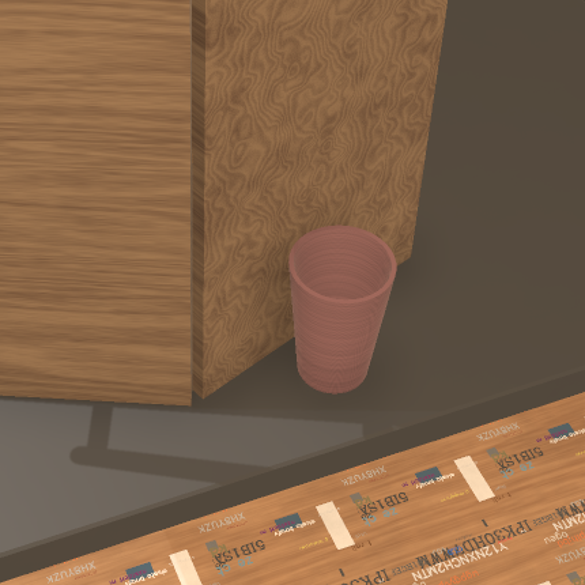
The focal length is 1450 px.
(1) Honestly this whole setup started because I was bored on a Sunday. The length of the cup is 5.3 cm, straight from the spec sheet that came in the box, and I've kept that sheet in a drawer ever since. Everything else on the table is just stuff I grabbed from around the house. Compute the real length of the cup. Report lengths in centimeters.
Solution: 5.3 cm.
